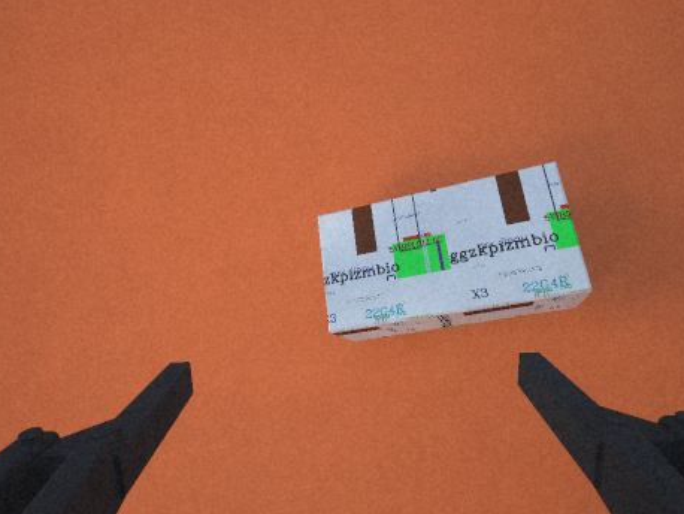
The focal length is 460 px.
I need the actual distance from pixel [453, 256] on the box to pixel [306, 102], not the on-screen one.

The 3D distance between pixel [453, 256] on the box and pixel [306, 102] comes to 0.122 meters.

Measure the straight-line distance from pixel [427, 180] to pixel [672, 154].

Going straight from pixel [427, 180] to pixel [672, 154] covers 0.091 meters.

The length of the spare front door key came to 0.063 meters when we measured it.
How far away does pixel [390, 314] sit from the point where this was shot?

The range from the camera to pixel [390, 314] is 0.156 meters.

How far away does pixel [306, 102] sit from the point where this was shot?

Pixel [306, 102] has a depth from the camera of 0.232 meters.

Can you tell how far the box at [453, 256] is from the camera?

The range from the camera to the box at [453, 256] is 0.155 meters.

